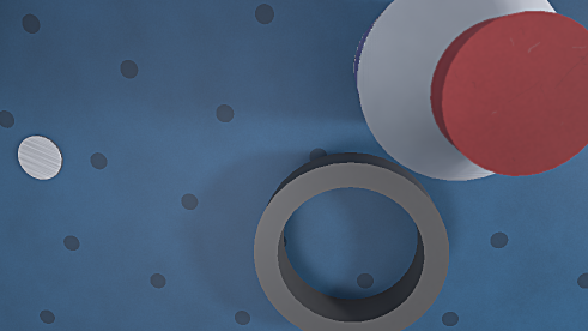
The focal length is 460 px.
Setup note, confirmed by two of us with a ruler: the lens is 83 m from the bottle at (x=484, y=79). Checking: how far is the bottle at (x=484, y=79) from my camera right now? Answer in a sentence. Roughly 83 millimeters. The 83 m figure must have the wrong number or unit.
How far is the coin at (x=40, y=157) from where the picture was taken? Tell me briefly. About 268 millimeters.
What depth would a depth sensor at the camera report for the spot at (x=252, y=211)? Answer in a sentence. It's roughly 264 millimeters from the lens.
